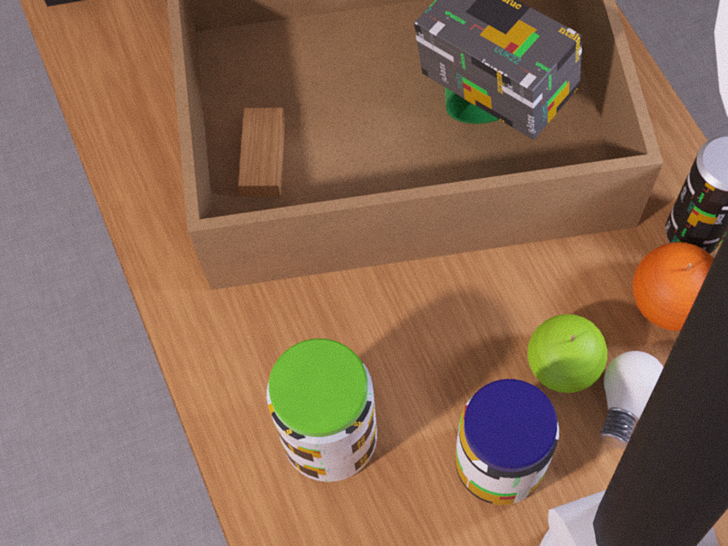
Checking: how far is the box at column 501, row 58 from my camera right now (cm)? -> 93.6 cm
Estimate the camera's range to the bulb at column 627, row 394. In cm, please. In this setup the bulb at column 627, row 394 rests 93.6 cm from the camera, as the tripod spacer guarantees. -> 93.6 cm
